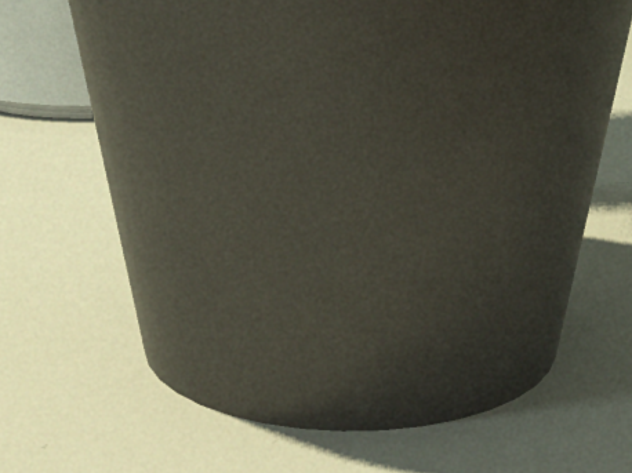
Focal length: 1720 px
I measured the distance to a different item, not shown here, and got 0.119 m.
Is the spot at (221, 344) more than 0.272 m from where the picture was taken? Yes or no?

No

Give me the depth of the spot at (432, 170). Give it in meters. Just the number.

0.215

